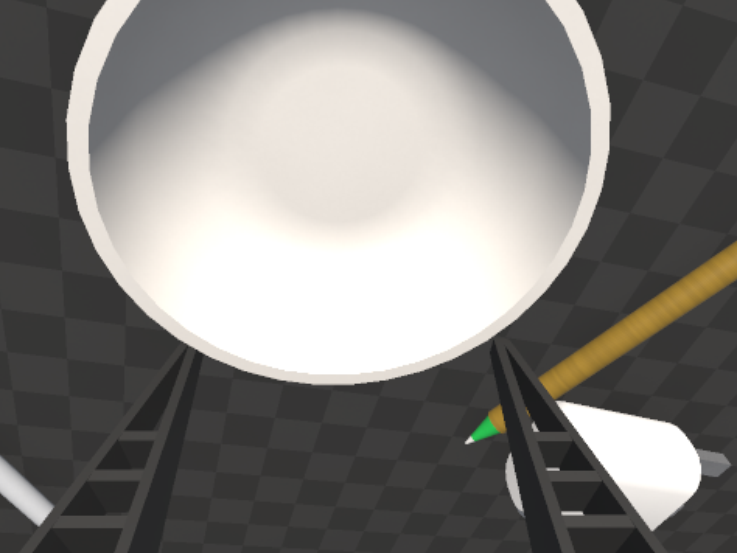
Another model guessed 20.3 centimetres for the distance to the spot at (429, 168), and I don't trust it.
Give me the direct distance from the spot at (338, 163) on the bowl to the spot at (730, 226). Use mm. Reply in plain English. It's about 97 mm.
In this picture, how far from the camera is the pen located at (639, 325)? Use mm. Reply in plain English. It's 139 mm away.
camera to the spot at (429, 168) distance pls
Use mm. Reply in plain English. About 110 mm from the camera.
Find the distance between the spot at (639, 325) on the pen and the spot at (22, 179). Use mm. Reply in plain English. Estimated: 147 mm.
